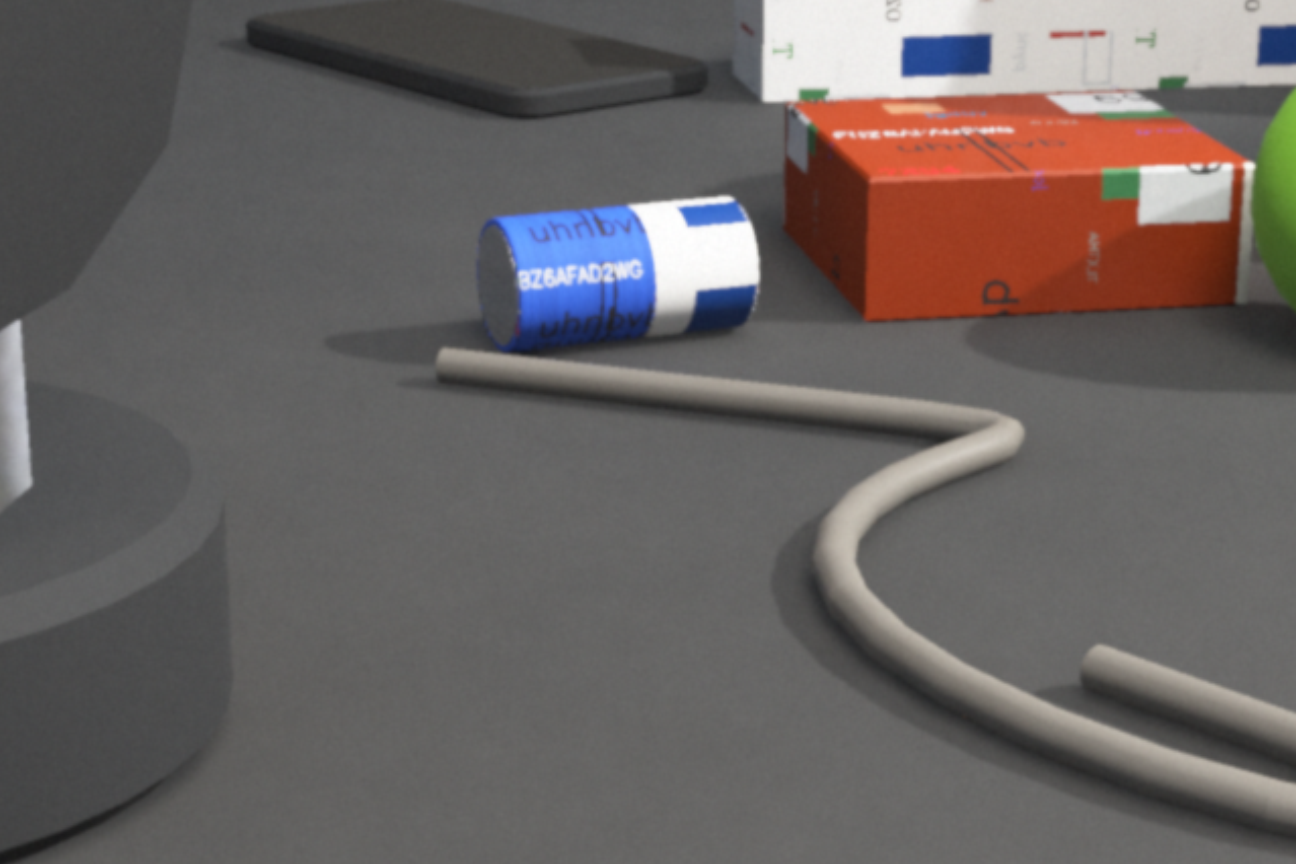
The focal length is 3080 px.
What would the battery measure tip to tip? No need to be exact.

5 cm

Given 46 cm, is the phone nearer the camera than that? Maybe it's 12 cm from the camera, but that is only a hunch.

No

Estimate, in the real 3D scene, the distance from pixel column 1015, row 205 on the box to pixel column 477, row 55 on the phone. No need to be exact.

27 cm

